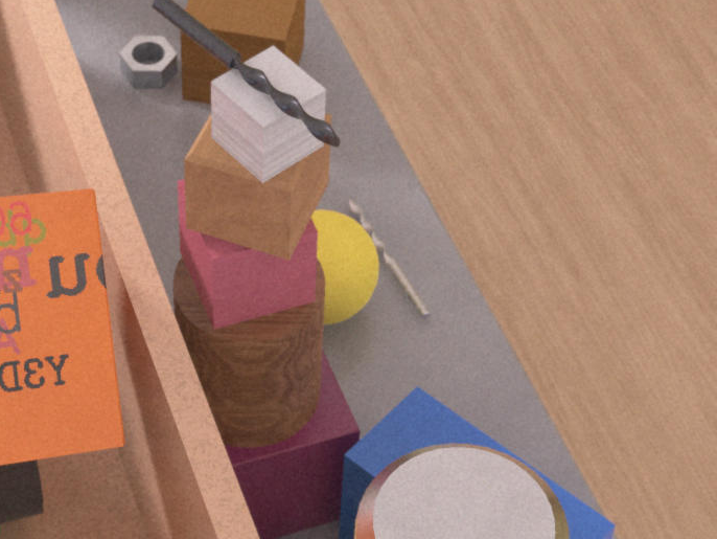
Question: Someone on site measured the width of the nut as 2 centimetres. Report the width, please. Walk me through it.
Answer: Real size ≈ 2.0 cm (given)
So the width is 2.0 cm.
